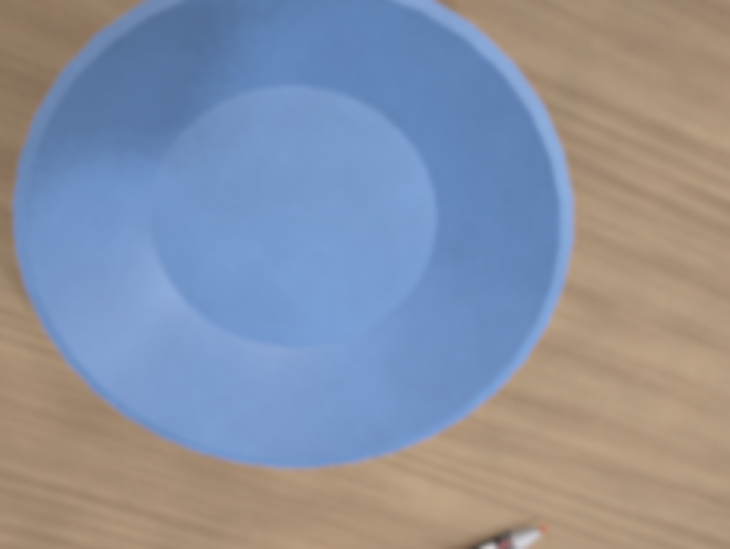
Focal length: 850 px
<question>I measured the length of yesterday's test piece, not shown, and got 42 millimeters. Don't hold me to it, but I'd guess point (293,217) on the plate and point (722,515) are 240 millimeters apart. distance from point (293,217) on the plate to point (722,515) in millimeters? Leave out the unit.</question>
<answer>192</answer>
